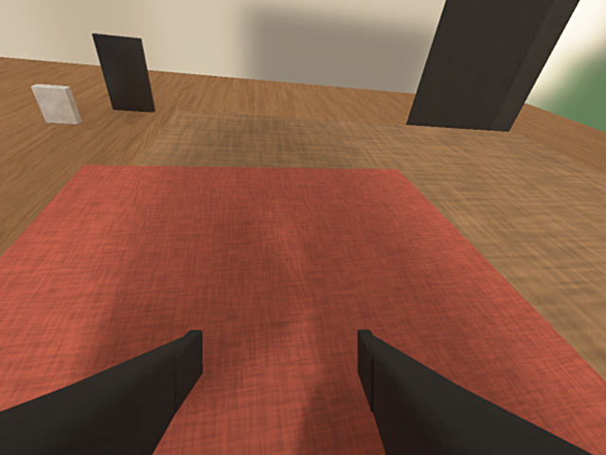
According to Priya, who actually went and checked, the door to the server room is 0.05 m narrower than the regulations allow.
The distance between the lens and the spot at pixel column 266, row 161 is 0.29 m.
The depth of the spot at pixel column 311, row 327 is 0.14 m.
